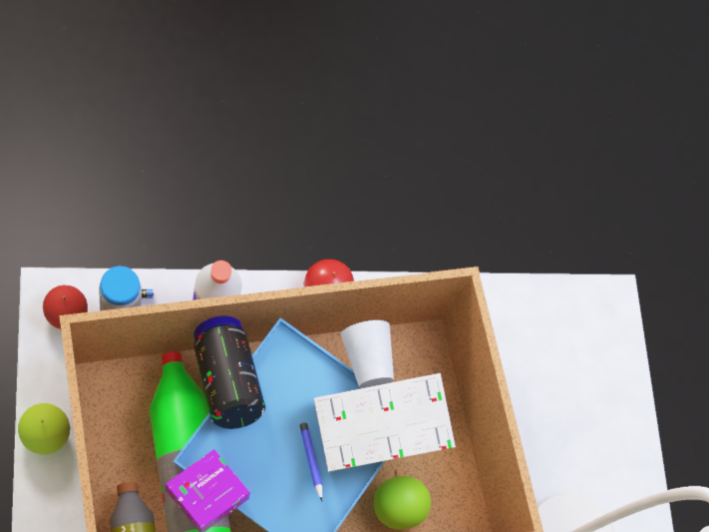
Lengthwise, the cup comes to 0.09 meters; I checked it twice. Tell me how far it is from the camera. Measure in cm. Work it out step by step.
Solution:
Actual span = 9.0 cm (from the question)
Edge pixels: (363, 323), (375, 385)
Apparent span = sqrt((375 - 363)**2 + (385 - 323)**2) = 63 px
Focal length ~ 1160 px
Distance = focal length * actual span / apparent span = 1160 * 9.0 / 63 = 165.7 cm
